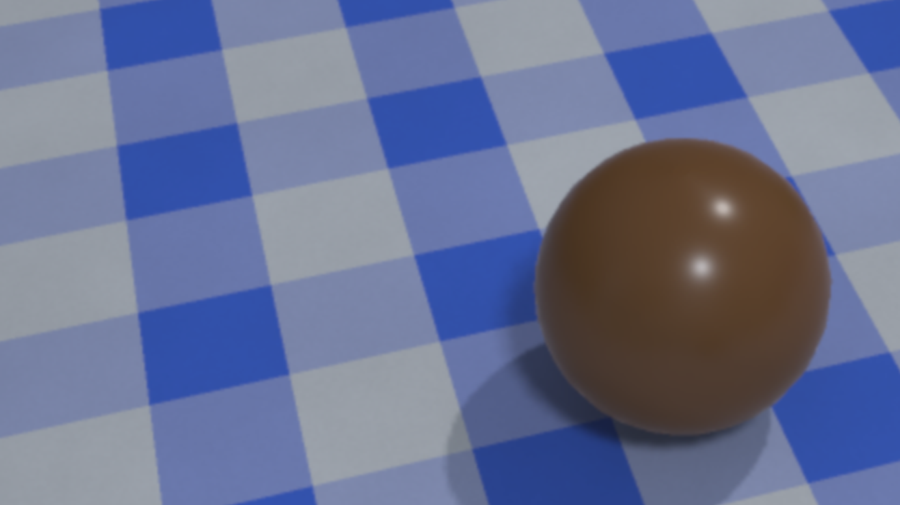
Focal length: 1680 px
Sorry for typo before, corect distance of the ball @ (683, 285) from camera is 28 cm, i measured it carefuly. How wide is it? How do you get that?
Depth = 28.0 cm (given)
Endpoints: (536, 287), (829, 287)
Span in the image = 829 - 536 = 293 px
Physical span = depth * span in the image / focal length = 28.0 * 293 / 1680 = 4.9 cm
